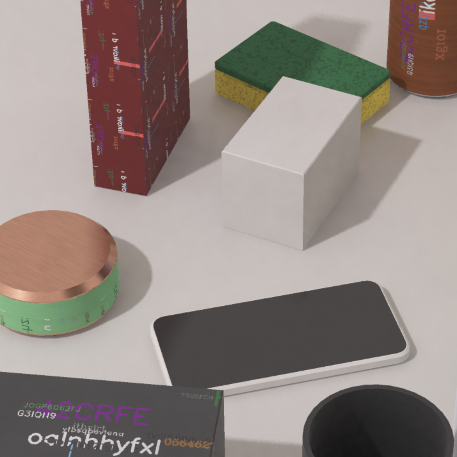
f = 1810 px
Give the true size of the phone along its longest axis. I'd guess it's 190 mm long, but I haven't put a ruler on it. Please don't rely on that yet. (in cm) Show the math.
Depth: about 107.2 cm
Edge pixels: (159, 362), (397, 319)
Apparent span = sqrt((397 - 159)^2 + (362 - 319)^2) = 242 px
Real span = depth * apparent span / focal length = 107.2 * 242 / 1810 = 14.3 cm
